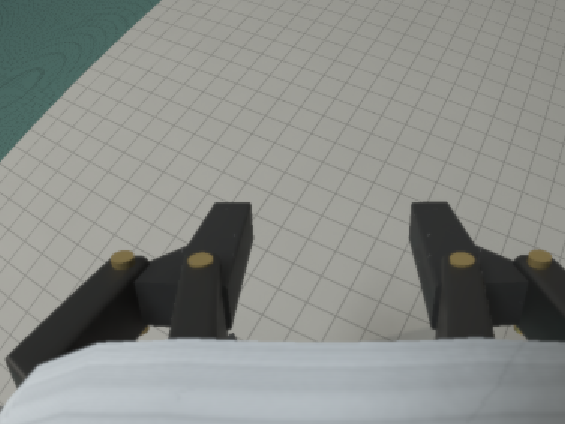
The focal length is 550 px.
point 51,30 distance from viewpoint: 67.8 inches
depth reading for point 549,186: 9.8 inches
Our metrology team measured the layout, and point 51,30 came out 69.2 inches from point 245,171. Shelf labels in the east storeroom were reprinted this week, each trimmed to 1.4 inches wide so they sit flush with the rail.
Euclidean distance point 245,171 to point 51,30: 69.2 inches
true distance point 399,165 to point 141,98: 5.9 inches
